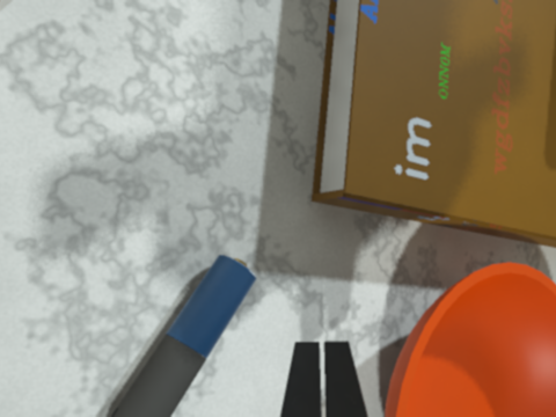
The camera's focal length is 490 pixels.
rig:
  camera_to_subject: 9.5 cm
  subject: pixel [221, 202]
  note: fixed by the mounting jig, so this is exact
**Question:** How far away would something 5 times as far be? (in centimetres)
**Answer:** 47.5 cm.

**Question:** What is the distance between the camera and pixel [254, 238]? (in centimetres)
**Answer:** Around 9.8 cm.

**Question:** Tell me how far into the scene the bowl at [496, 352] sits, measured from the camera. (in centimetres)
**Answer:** Around 12.7 cm.

